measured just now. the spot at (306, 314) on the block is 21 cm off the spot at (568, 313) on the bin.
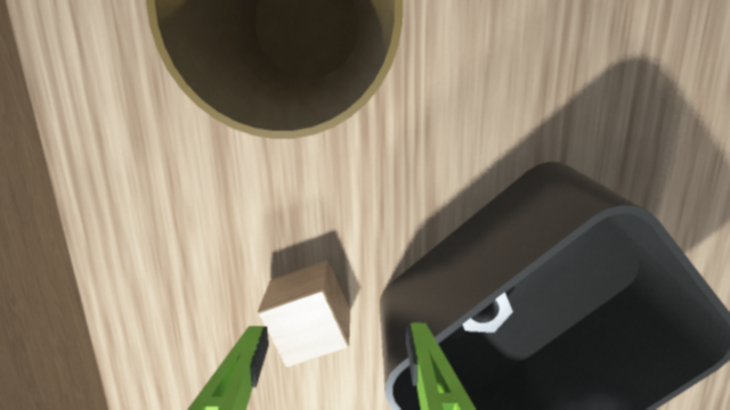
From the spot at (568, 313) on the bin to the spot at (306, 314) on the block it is 21 cm.
